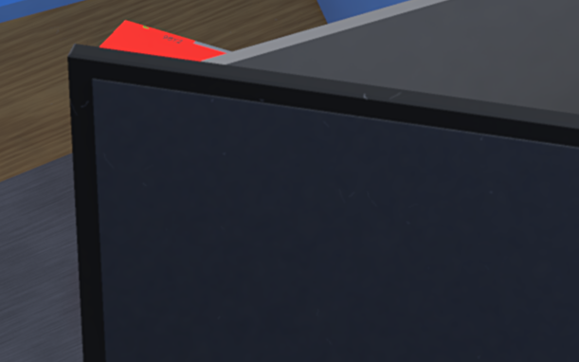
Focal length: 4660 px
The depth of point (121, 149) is 1.65 meters.
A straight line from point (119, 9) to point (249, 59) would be 1.81 meters long.
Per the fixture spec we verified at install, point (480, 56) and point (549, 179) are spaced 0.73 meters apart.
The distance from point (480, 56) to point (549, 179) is 0.73 meters.
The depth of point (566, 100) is 2.53 meters.
